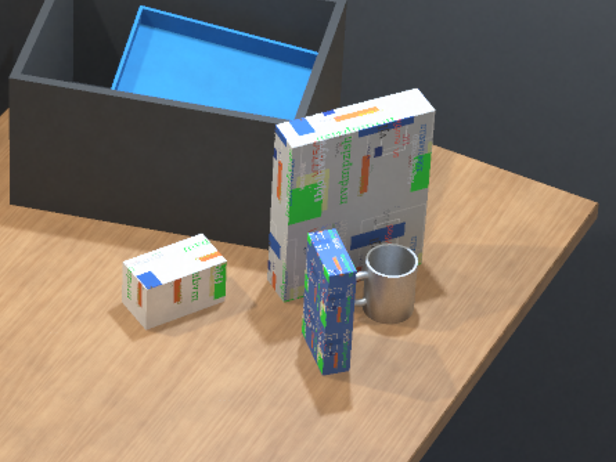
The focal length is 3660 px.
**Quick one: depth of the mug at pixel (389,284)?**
4.84 m.

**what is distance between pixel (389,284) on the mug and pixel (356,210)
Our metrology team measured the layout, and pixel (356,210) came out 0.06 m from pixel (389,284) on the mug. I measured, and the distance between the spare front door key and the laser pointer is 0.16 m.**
0.06 m.

